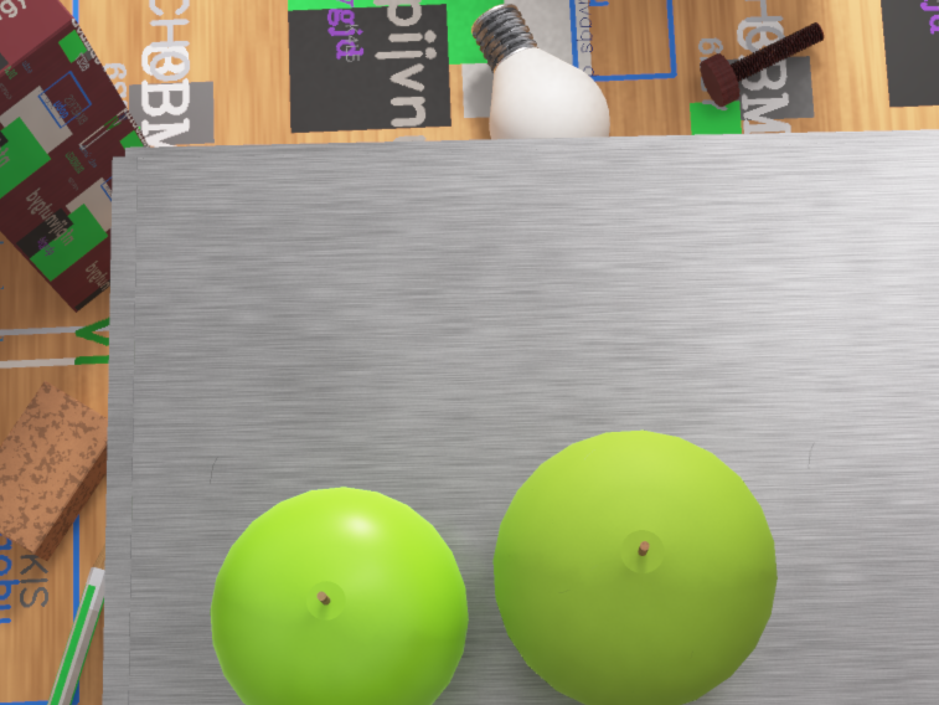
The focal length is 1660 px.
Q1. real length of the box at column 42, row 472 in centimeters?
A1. 7 centimeters

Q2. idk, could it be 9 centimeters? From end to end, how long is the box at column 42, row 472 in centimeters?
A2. 7 centimeters

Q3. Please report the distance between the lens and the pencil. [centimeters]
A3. 76.3 centimeters

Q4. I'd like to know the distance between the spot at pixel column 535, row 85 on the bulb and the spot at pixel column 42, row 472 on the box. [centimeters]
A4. 28.8 centimeters

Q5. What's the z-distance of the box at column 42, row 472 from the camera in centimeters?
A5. 76.5 centimeters

